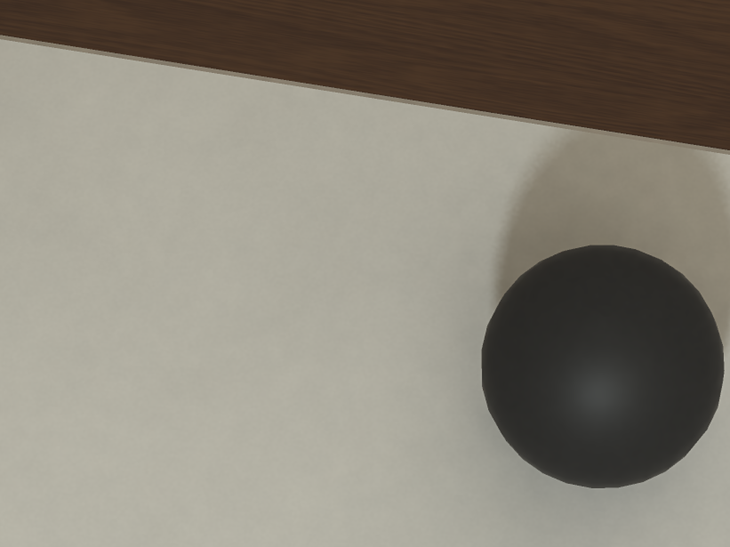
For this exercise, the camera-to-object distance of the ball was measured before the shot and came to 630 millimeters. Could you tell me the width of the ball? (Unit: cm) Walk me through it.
Depth ≈ 63.0 cm (from the question)
Edges: (482, 366), (724, 366)
Size in pixels = 724 - 482 = 242 px
Focal length ≈ 3880 px
Physical size = depth · size in pixels / focal length = 63.0 · 242 / 3880 = 3.9 cm
